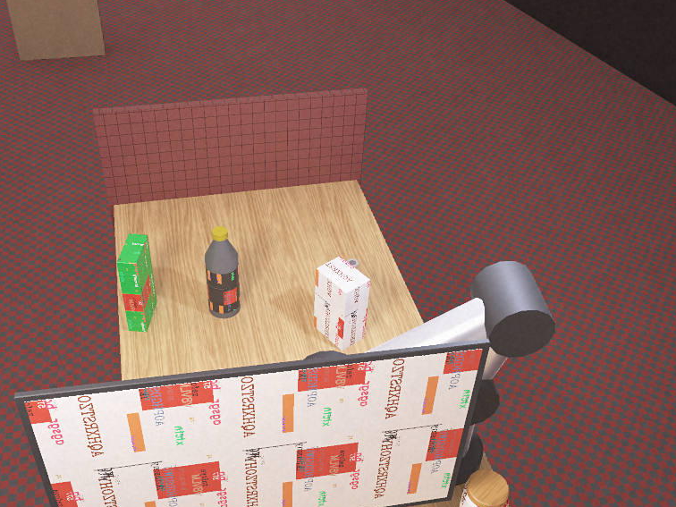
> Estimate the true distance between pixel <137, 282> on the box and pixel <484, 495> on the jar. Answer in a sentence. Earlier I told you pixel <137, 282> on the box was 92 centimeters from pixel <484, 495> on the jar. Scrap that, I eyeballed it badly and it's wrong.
The distance is about 73.4 centimeters.
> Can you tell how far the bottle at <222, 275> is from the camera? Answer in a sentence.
I'd say 150 centimeters.
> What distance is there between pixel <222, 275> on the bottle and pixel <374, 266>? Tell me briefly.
Close to 37.9 centimeters.
